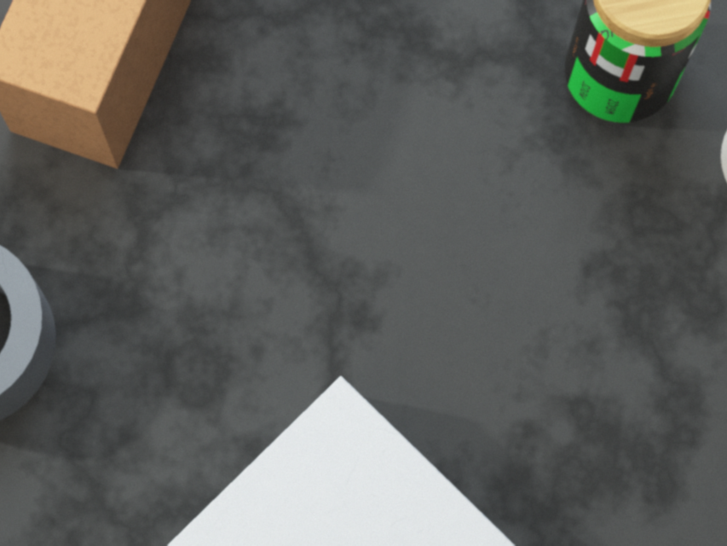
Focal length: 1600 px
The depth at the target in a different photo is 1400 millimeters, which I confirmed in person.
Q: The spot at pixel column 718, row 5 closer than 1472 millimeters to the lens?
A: yes
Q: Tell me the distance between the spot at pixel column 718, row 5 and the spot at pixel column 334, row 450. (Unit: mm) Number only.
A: 411
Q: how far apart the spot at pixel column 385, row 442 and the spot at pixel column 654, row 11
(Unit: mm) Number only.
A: 300
